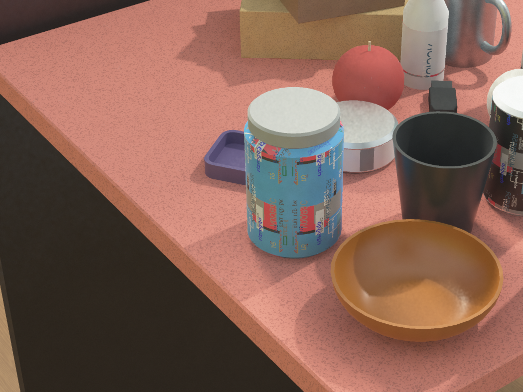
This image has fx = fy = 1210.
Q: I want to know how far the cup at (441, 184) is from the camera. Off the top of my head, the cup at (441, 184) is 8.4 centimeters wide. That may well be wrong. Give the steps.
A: Actual size ≈ 8.0 cm
Edges: (395, 159), (486, 178)
Size in the image = √((486 - 395)² + (178 - 159)²) = 93 px
Depth = focal length · actual size / size in the image = 1210 · 8.0 / 93 = 104.1 cm
